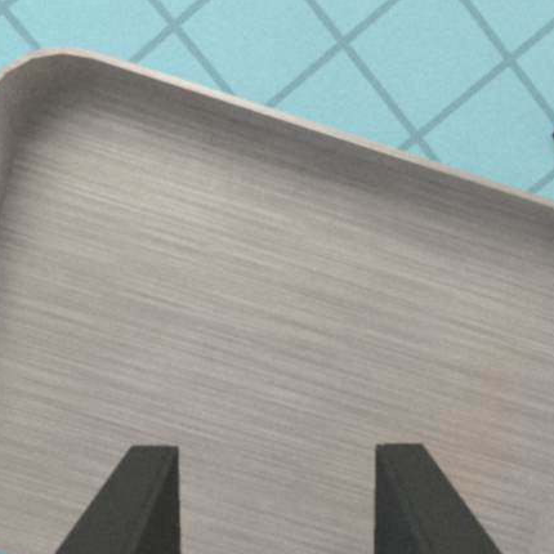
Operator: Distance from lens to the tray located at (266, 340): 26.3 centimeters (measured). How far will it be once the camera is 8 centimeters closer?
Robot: 18.3 centimeters.
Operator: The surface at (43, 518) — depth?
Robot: 25.7 centimeters.
